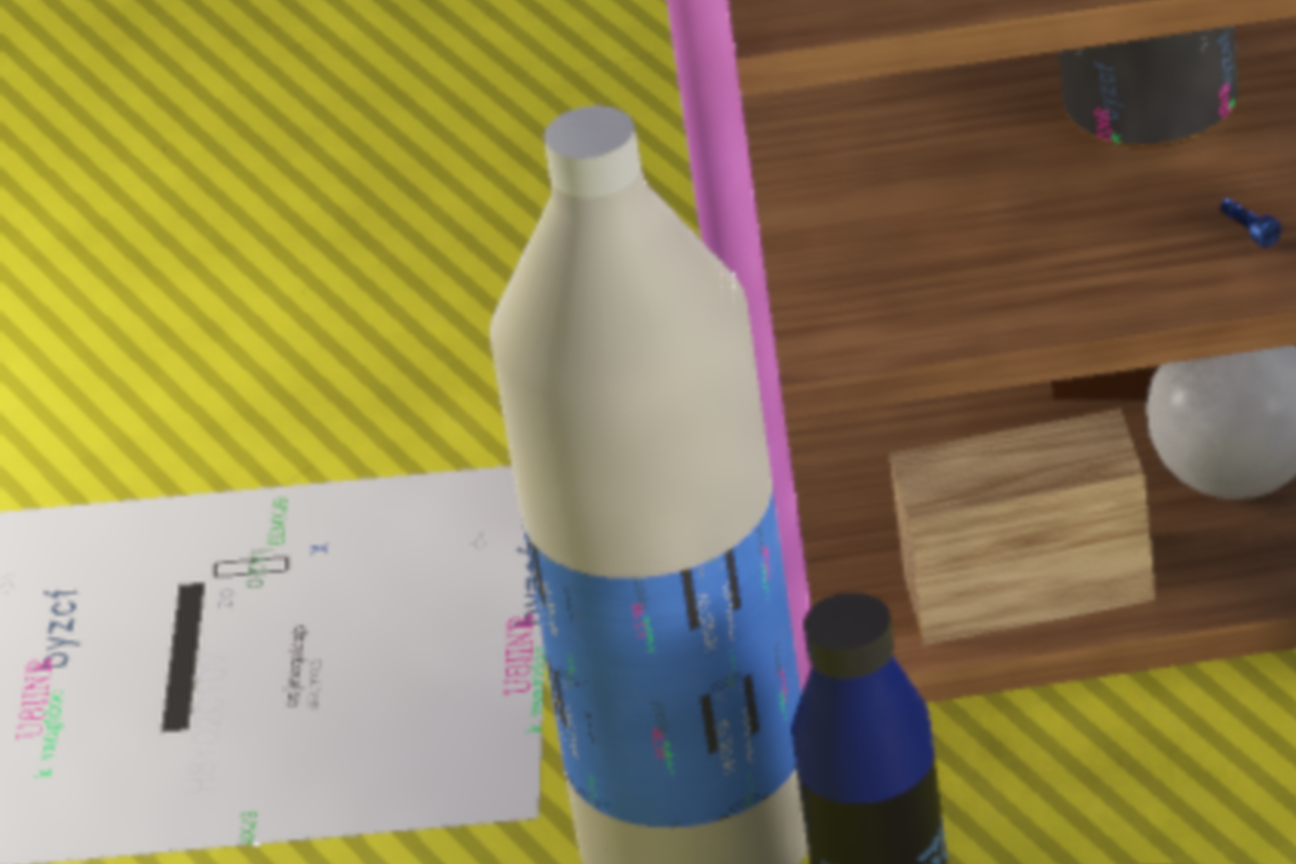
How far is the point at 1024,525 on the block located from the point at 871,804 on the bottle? 0.19 metres.
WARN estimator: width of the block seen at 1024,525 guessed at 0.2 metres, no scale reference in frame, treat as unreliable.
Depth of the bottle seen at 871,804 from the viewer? 1.98 metres.
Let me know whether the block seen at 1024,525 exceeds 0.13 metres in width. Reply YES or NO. NO.
